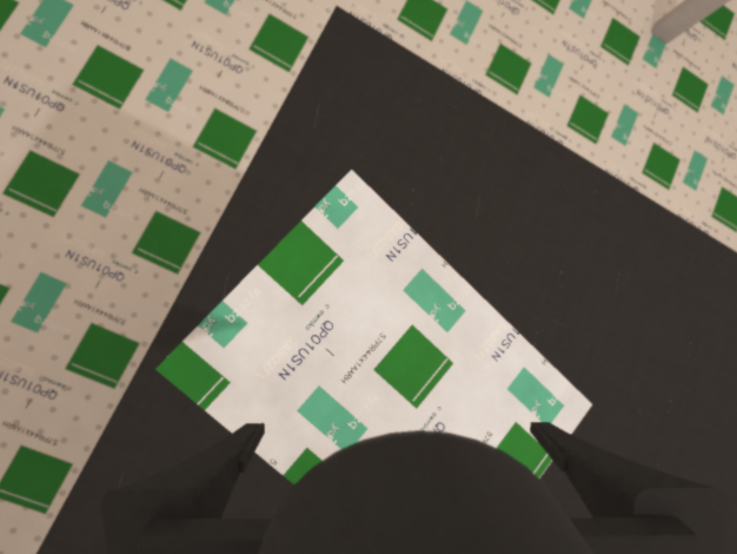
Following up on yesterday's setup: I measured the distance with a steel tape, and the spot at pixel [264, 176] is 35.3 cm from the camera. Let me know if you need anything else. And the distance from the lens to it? 35.3 cm
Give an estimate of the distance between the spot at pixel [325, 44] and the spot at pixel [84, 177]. roughly 128.9 cm
